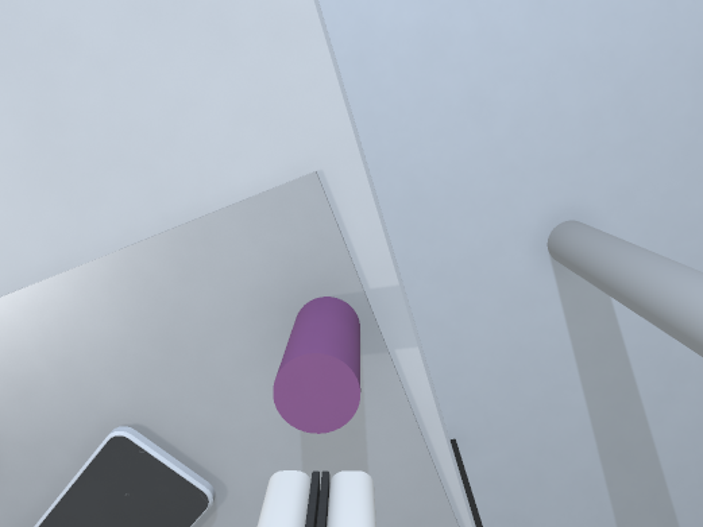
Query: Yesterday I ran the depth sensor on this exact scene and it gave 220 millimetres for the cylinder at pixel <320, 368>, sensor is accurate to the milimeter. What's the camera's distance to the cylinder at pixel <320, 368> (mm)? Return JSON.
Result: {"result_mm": 220}
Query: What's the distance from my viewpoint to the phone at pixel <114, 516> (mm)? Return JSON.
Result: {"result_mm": 318}
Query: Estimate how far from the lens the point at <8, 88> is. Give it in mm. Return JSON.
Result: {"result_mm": 272}
